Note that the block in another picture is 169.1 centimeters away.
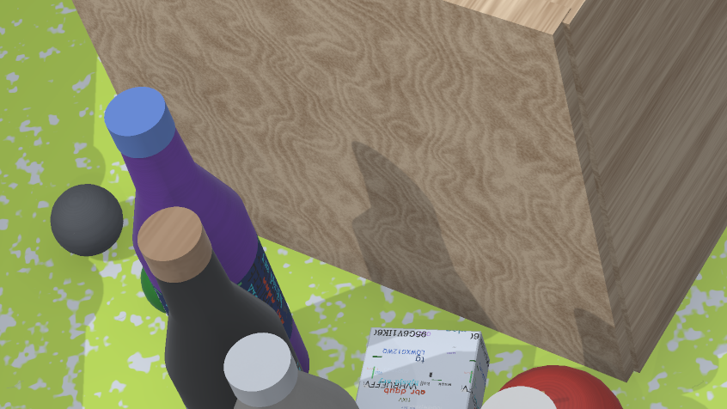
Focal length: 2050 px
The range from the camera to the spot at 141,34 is 108.5 centimeters.
